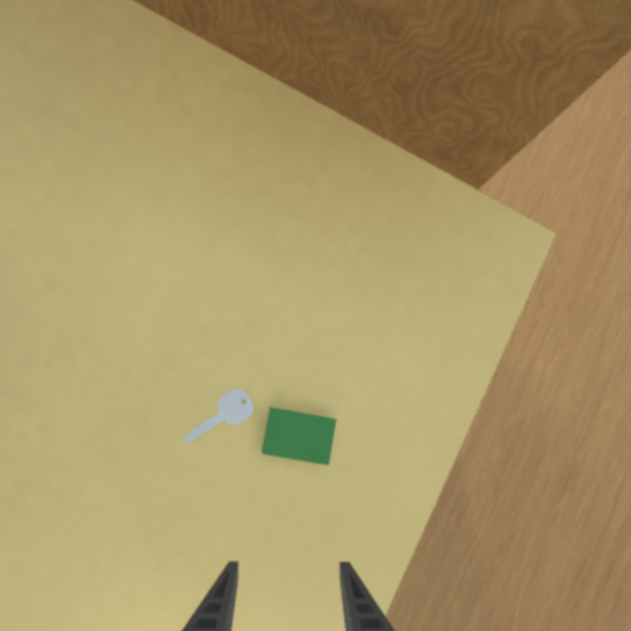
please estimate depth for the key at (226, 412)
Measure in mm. 348 mm
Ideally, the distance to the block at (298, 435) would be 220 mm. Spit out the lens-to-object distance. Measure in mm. 336 mm
